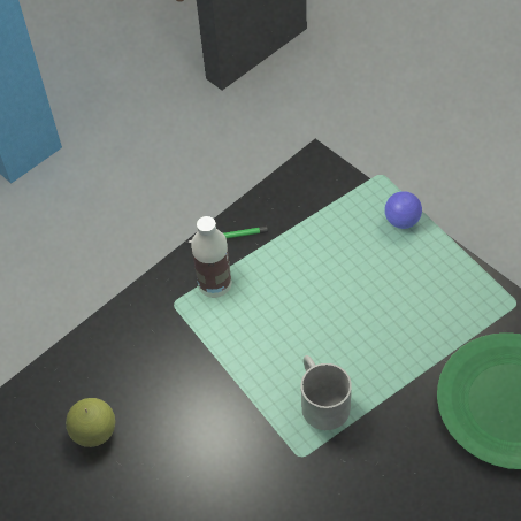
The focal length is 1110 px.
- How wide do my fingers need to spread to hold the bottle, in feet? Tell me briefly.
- In reality, the bottle is 0.2 feet wide.
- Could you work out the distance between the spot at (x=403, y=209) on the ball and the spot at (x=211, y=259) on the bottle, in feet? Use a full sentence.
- The vector from the spot at (x=403, y=209) on the ball to the spot at (x=211, y=259) on the bottle has a length of 1.2 feet.
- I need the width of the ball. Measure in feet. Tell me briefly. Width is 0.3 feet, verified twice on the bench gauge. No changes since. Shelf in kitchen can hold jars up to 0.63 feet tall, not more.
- The true width of the ball is 0.3 feet.
